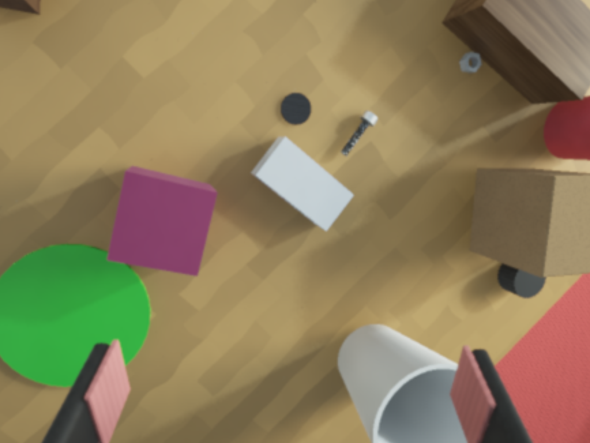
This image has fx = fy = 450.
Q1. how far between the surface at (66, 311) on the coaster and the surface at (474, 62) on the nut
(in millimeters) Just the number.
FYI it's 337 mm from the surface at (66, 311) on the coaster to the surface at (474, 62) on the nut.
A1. 337

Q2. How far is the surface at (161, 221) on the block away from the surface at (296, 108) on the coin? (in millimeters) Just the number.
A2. 123

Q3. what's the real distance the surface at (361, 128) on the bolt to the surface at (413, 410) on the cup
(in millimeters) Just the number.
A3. 210

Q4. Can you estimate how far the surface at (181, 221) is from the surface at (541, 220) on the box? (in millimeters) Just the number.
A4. 230

